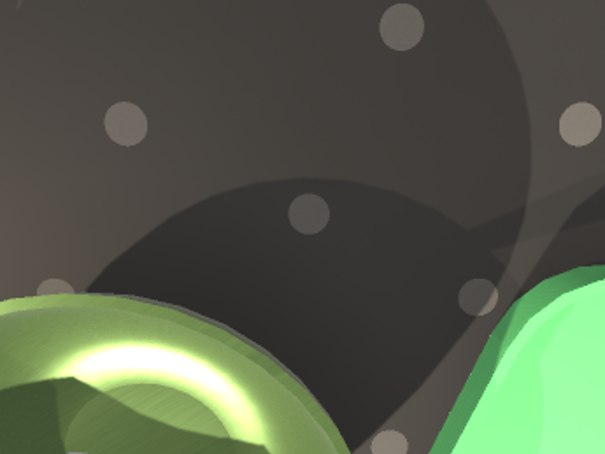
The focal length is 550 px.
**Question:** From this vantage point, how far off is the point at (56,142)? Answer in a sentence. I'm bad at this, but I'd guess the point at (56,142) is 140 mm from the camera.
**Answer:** That's 168 mm.

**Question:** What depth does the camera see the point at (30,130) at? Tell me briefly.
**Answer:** 168 mm or so.

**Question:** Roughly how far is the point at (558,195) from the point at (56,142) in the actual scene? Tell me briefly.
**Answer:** Roughly 151 mm.

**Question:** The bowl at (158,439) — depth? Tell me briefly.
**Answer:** 181 mm.

